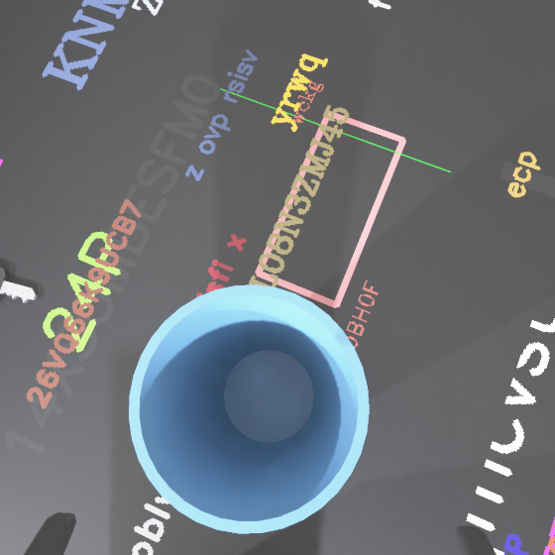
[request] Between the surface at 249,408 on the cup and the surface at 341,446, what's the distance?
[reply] ~8.8 centimeters.
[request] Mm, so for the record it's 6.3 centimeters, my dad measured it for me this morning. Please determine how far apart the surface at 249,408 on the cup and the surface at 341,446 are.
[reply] 6.3 centimeters.
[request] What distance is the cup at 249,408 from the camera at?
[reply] ~16.3 centimeters.
